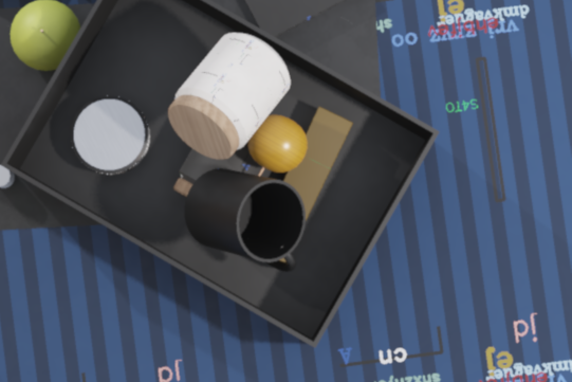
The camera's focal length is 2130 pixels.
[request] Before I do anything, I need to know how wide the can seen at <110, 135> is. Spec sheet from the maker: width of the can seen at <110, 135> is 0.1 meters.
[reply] 0.1 meters.
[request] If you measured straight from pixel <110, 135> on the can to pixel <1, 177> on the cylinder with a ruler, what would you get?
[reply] 0.15 meters.
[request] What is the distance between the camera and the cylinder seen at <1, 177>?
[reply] 2.72 meters.
